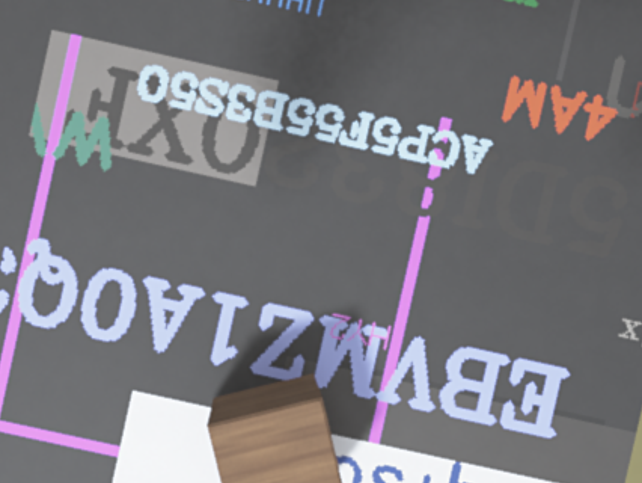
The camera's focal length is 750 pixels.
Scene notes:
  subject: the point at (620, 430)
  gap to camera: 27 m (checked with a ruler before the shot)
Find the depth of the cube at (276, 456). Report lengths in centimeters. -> approx. 22.2 cm
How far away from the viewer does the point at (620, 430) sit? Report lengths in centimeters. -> It looks closer to 26.7 cm, so I'd double-check that 27 m.
